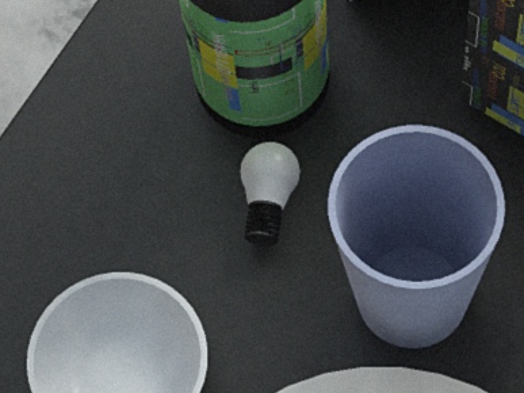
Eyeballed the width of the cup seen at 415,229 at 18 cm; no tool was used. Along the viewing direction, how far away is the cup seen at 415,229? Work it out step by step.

Physical span ≈ 7.2 cm
Edge pixels: (343, 259), (503, 204)
Apparent span = √((503 − 343)² + (259 − 204)²) = 169 px
Focal length ≈ 1970 px
Distance = focal length × physical span / apparent span = 1970 × 7.2 / 169 = 83.9 cm
